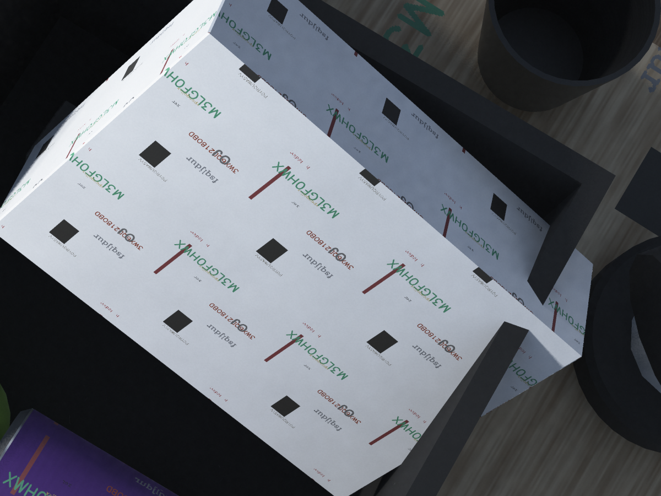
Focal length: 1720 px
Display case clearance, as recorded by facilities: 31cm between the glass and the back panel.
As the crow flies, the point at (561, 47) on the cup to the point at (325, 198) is 32.4cm.
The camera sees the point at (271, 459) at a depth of 93.1cm.
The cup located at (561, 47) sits 99.2cm from the camera.
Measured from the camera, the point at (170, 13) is 85.1cm away.
